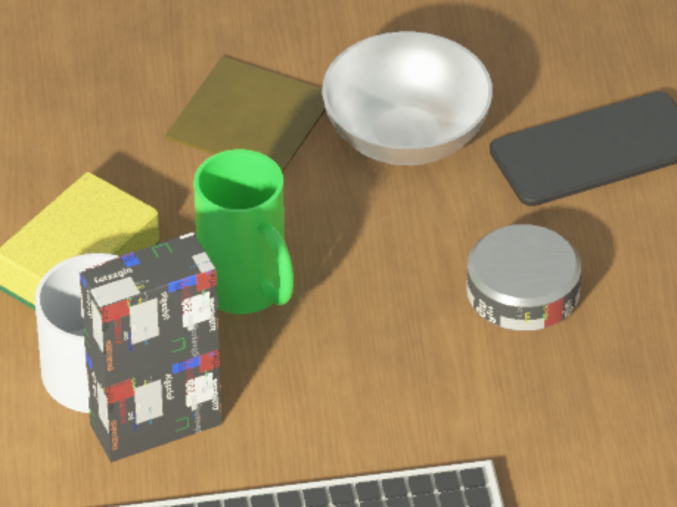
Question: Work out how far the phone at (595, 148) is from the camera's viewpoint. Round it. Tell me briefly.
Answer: Maybe 3 m.

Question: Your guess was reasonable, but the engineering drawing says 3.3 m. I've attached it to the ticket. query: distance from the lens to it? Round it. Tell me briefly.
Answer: Based on your figure, 3.3 m.

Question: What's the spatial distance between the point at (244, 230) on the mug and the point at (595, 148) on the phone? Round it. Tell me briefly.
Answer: Straight line: 0.4 m.

